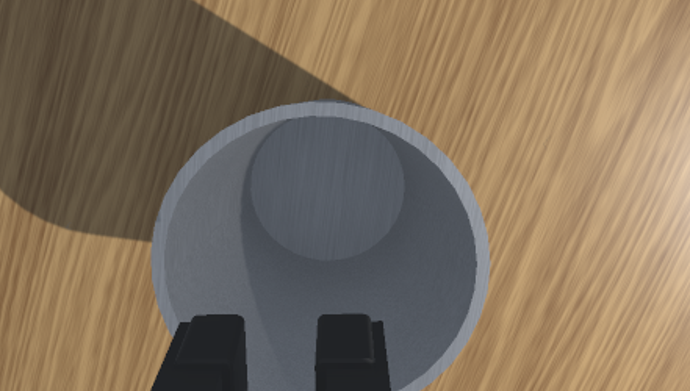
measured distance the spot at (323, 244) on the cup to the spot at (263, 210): 0.02 metres
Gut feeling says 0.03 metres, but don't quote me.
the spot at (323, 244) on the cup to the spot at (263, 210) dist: 0.02 metres
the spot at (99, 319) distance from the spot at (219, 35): 0.1 metres
